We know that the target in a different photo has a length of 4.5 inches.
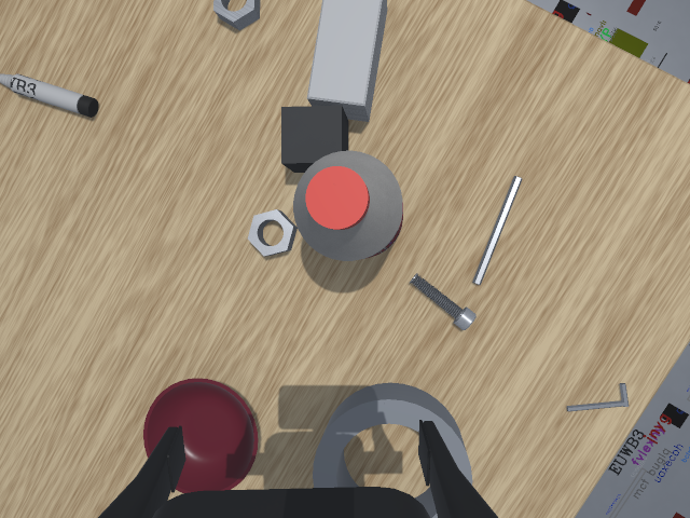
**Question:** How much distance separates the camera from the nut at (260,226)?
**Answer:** Somewhere near 16.7 inches.

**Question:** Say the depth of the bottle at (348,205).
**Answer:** Roughly 10.3 inches from the viewpoint.

